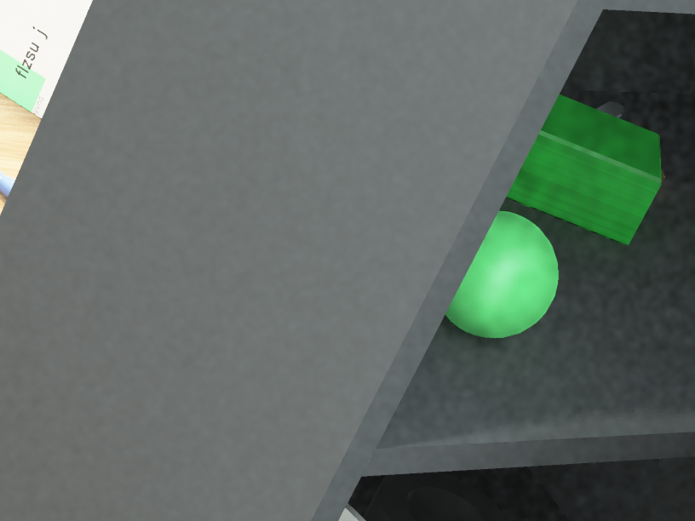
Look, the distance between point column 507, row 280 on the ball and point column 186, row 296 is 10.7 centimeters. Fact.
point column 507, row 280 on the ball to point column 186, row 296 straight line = 10.7 centimeters
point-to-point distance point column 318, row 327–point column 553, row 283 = 10.3 centimeters
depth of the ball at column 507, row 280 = 117.5 centimeters
